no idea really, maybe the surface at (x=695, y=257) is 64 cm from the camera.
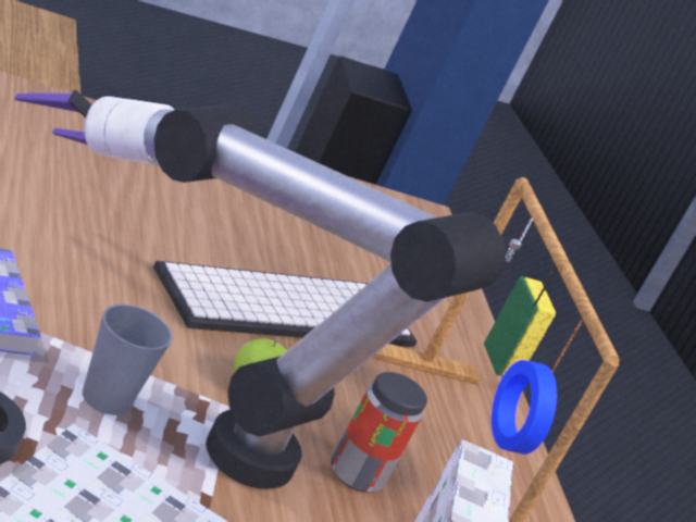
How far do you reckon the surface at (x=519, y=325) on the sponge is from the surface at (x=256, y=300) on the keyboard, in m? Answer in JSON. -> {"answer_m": 0.37}
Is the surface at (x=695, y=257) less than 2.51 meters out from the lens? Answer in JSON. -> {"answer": false}
